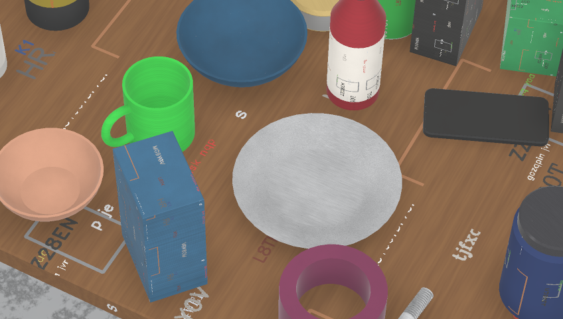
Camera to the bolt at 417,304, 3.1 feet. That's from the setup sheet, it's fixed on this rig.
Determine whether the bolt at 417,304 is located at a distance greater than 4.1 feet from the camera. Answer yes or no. no
